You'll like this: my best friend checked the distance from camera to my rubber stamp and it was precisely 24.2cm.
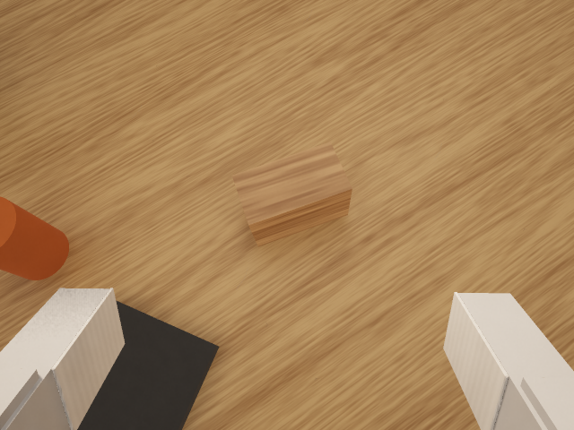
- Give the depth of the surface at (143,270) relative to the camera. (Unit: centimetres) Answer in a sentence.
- Its depth is about 25cm.
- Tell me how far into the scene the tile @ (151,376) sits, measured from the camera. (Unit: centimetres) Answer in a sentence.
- I'd say 21.9cm.
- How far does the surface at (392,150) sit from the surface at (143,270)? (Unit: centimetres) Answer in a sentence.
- I get 17.7cm.
